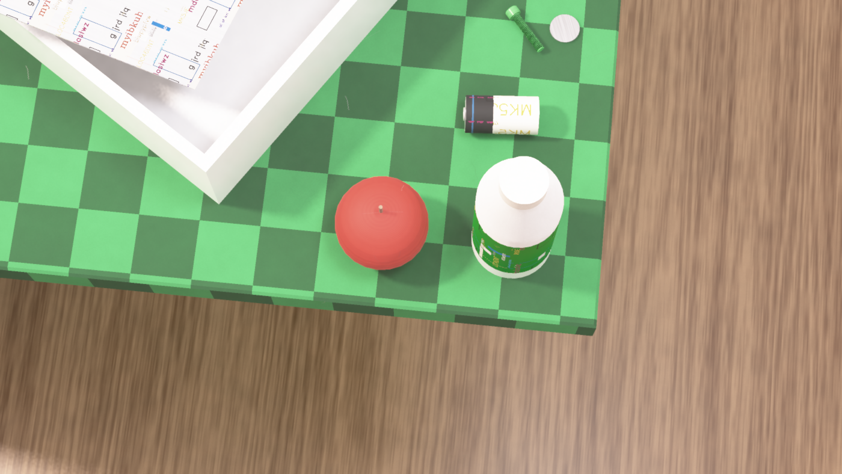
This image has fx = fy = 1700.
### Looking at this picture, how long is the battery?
2 in

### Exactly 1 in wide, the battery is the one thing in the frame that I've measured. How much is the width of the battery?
1 in

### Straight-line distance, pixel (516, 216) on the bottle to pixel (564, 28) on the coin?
8.2 in

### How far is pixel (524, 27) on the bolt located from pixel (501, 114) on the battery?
3 in

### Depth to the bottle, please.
41 in

